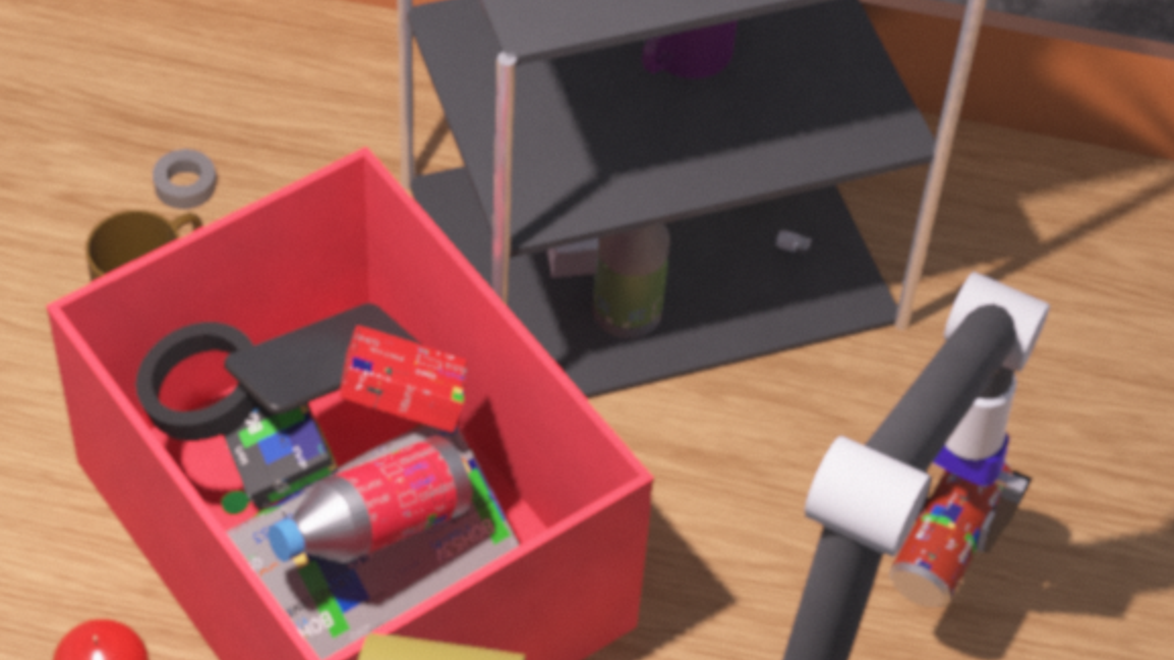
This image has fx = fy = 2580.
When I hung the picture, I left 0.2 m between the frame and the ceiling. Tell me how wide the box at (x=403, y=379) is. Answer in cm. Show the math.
Distance from the camera ~ 202.2 cm
Opposite edges: (347, 360), (463, 397)
Size in pixels = sqrt((463 - 347)**2 + (397 - 360)**2) = 122 px
True size = distance from the camera * size in pixels / focal length = 202.2 * 122 / 2580 = 9.6 cm
